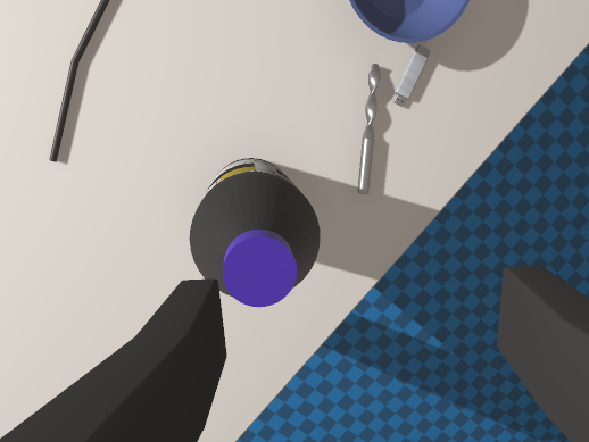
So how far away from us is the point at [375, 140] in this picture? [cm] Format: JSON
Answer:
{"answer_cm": 35.4}
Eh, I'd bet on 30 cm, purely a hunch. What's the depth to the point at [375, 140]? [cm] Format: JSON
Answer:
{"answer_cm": 35.4}
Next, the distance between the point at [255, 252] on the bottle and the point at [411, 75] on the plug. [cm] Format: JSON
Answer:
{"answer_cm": 23.2}
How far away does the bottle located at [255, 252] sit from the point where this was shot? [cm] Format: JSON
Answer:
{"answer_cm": 17.7}
